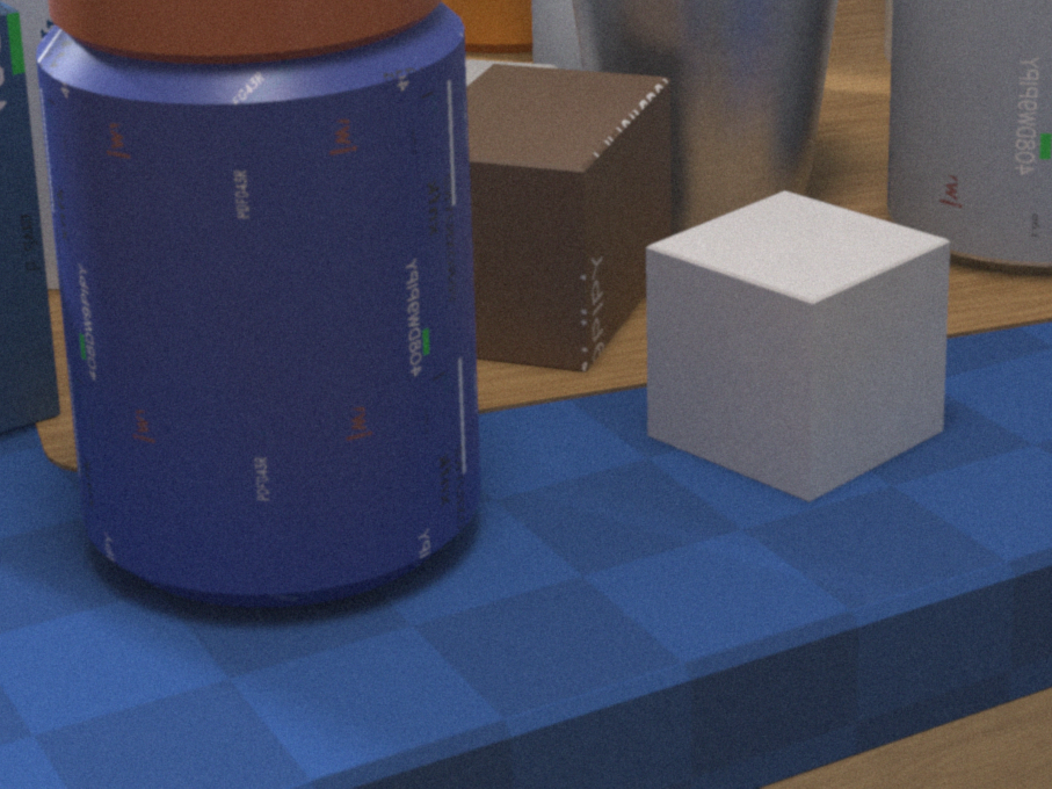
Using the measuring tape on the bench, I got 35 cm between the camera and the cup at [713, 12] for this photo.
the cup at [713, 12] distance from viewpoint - 35 cm
